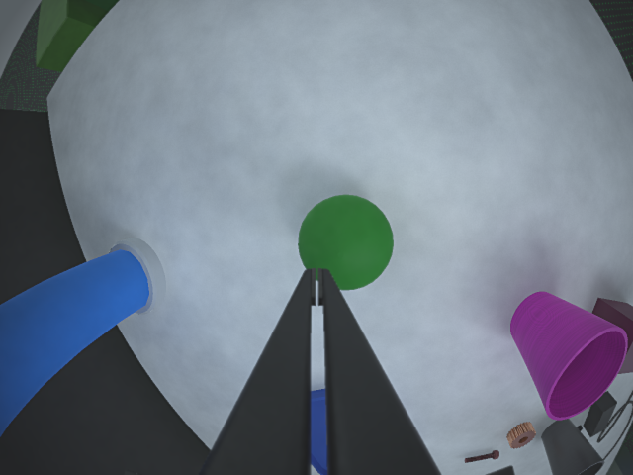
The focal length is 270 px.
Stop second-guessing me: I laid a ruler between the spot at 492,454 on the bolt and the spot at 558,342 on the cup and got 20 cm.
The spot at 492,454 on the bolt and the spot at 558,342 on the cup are 20 cm apart.
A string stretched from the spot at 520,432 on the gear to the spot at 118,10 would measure 59.8 cm.
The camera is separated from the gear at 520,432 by 16.4 cm.
